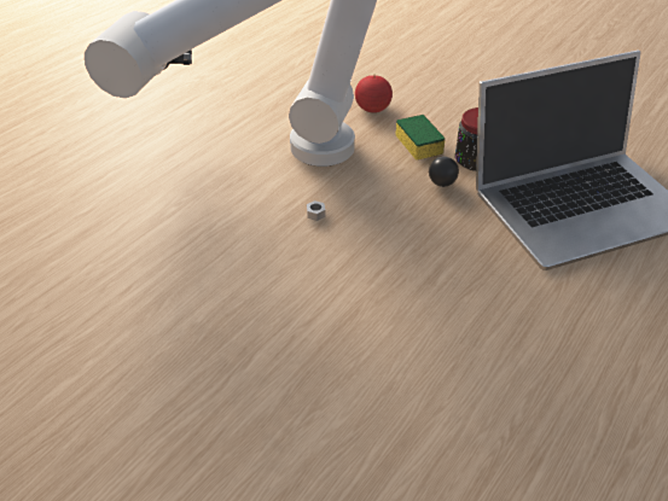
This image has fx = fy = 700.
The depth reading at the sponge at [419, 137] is 137.9 cm.
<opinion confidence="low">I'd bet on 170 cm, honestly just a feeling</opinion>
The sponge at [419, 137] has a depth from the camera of 137.9 cm.
